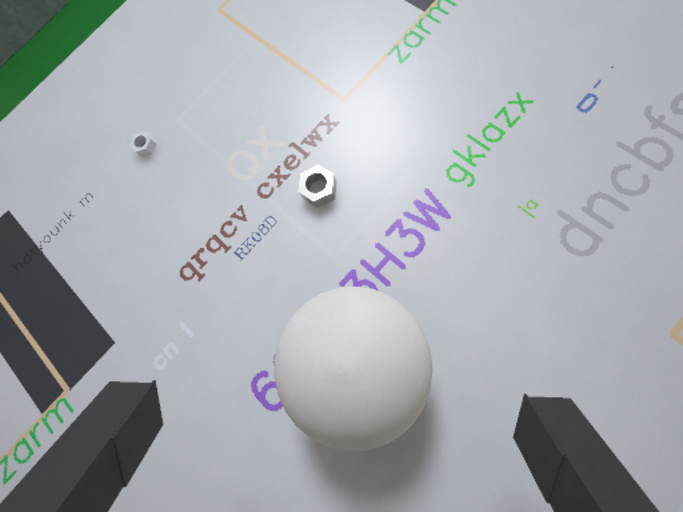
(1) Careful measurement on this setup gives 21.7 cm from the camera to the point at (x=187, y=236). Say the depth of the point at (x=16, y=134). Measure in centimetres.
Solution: 25.6
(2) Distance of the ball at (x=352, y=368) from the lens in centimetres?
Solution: 12.4
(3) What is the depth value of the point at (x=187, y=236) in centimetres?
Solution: 21.7
